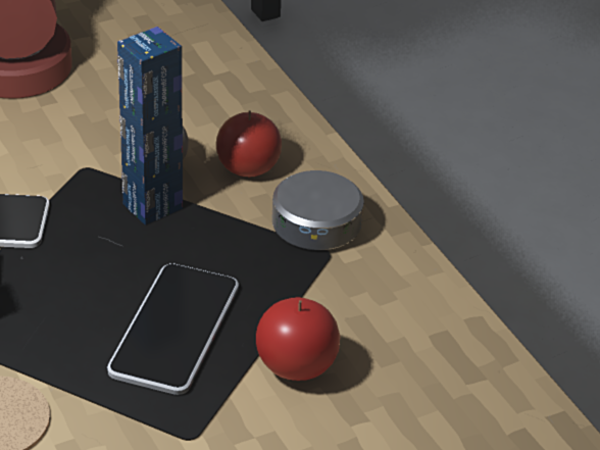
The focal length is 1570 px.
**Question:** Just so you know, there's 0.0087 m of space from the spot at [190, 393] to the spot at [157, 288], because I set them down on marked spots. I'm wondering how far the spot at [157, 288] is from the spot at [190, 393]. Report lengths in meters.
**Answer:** It looks closer to 0.13 m, so I'd double-check that 0.0087 m.

